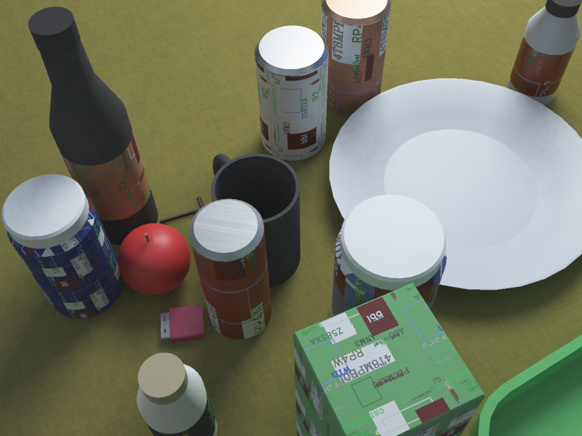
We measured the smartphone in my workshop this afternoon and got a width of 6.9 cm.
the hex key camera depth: 63.2 cm
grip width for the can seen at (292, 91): 6.4 cm
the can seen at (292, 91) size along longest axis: 13.1 cm
